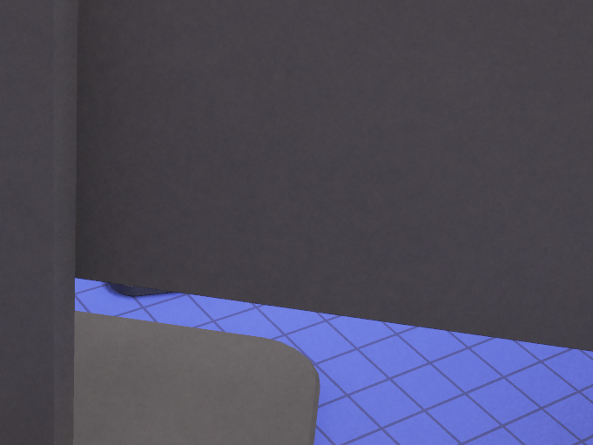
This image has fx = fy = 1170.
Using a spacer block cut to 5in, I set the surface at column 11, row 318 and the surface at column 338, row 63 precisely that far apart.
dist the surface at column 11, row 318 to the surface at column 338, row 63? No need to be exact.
5in
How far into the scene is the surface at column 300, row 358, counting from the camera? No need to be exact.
around 20in
